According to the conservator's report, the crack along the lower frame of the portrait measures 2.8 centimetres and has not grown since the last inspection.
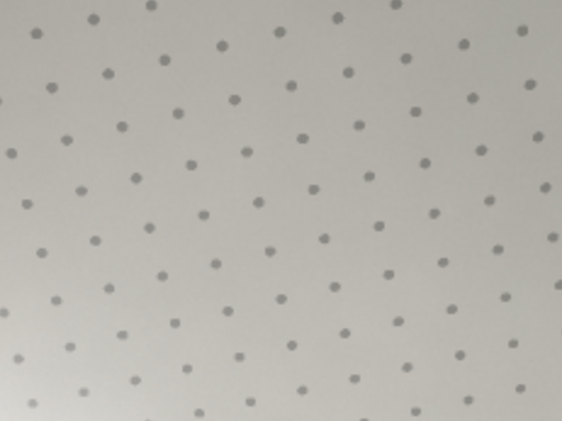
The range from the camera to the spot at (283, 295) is 29.9 centimetres.
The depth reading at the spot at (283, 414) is 31.1 centimetres.
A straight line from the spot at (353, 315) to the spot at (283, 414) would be 2.9 centimetres long.
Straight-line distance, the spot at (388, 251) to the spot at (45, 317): 7.5 centimetres.
